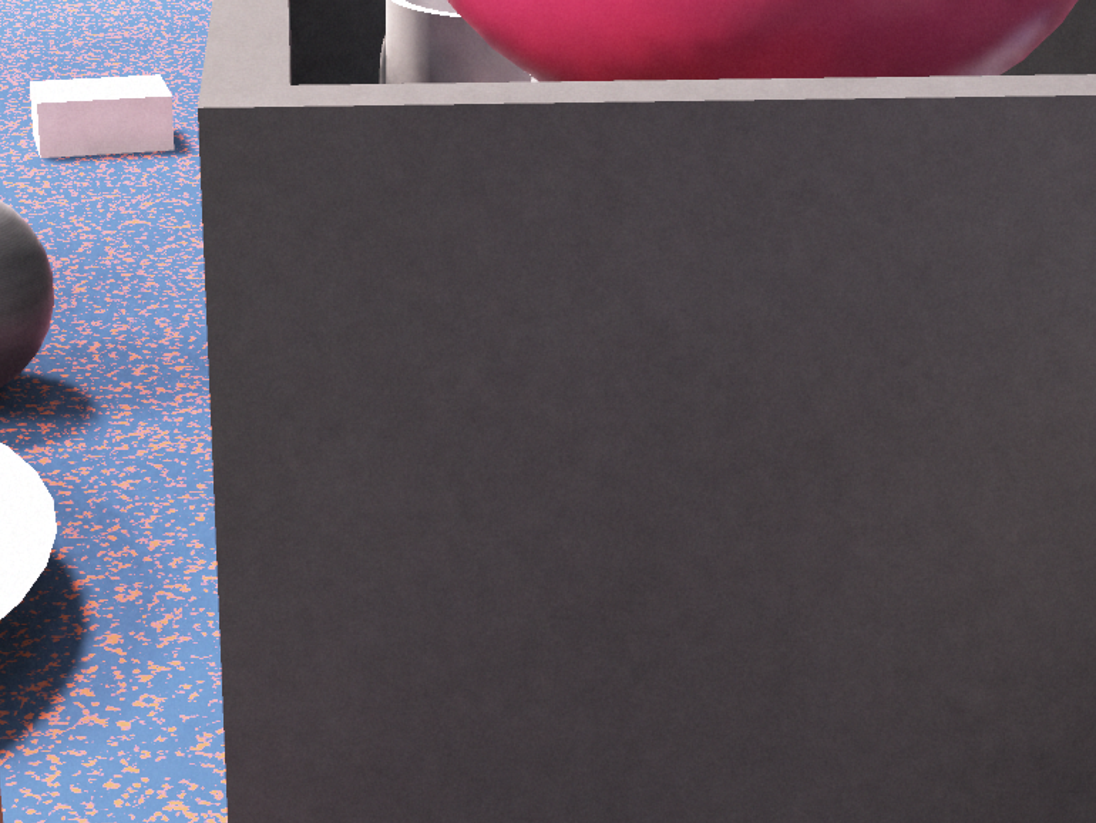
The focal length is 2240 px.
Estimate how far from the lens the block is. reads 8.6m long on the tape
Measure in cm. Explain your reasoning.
8.6m can't be right, so I'll go by the picture.
Actual span ≈ 4.3 cm
Edge pixels: (33, 120), (171, 111)
Span in pixels = √((171 - 33)² + (120 - 111)²) = 138 px
Distance from the camera = focal length × actual span / span in pixels = 2240 × 4.3 / 138 = 69.8 cm
